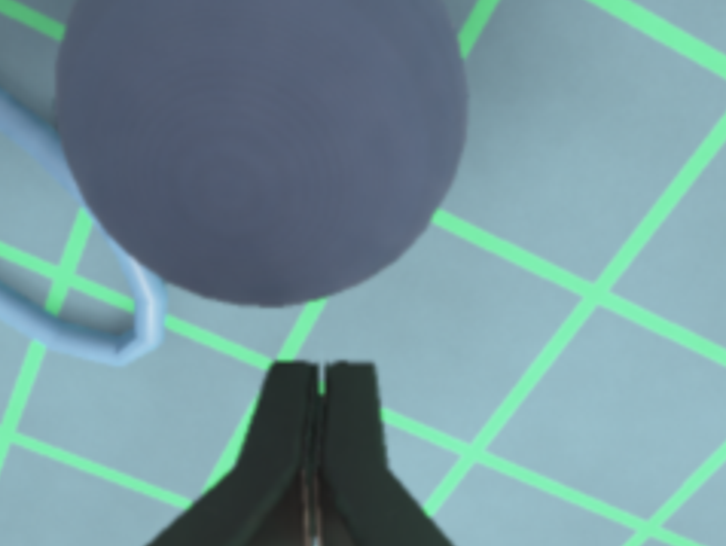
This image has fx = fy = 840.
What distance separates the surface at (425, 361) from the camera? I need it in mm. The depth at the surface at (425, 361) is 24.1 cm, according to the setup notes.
241
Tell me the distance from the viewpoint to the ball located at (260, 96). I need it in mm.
126
